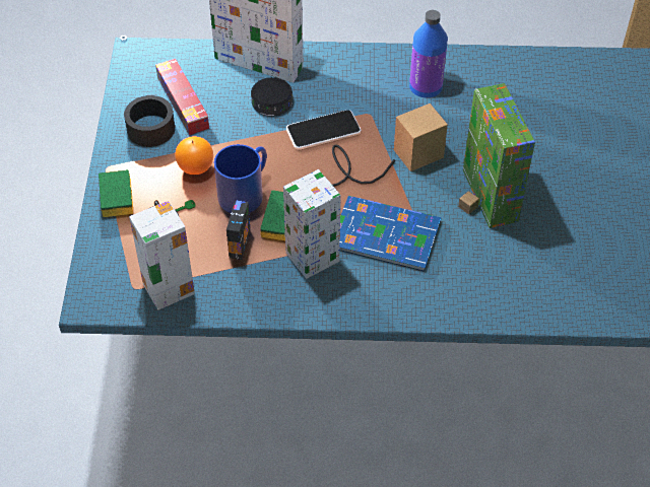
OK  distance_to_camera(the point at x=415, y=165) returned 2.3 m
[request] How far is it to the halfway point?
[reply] 1.15 m
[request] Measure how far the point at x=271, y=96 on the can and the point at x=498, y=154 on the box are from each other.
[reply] approx. 0.53 m
